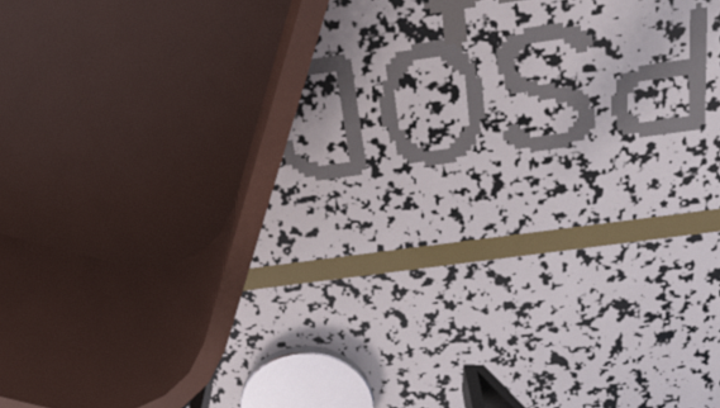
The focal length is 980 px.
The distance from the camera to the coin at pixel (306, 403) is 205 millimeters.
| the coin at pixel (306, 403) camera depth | 205 millimeters |
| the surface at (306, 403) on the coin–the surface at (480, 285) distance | 44 millimeters |
